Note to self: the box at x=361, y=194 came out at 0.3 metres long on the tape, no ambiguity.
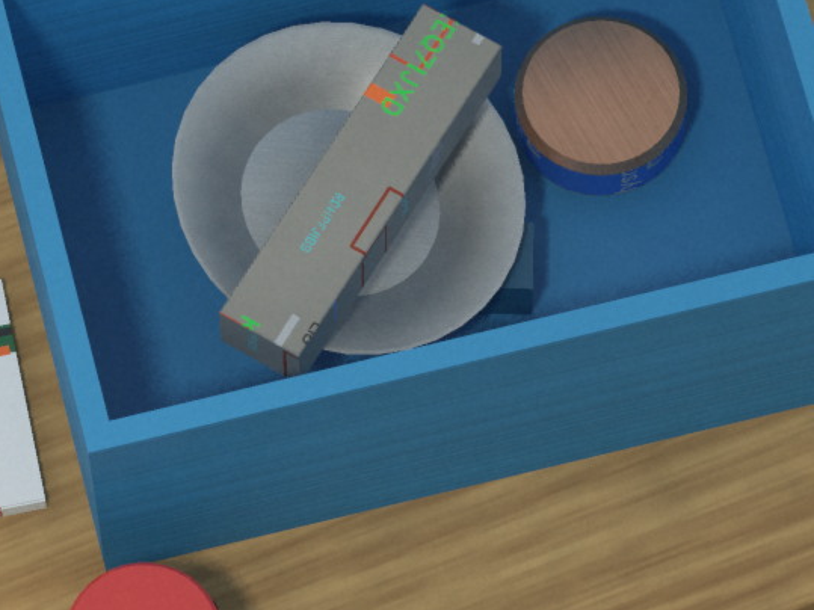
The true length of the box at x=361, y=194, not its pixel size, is 0.3 metres.
